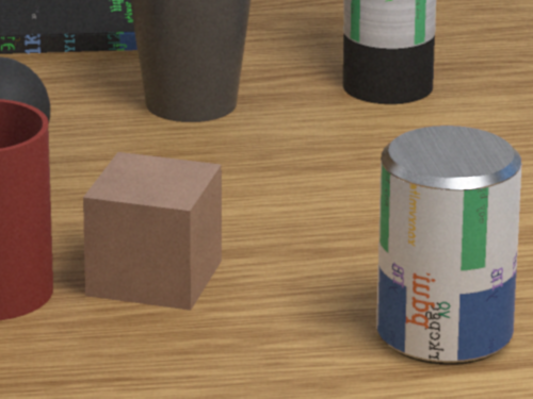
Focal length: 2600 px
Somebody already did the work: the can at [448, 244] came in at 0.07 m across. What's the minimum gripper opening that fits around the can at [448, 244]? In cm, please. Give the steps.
Real size = 7.0 cm, as given
No estimate is needed, so the answer is 7.0 cm.
